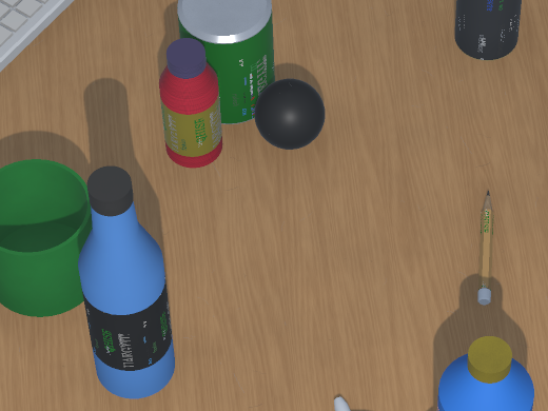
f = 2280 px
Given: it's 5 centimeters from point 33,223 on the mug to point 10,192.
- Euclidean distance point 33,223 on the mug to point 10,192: 5 centimeters
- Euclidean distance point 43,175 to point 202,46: 15 centimeters
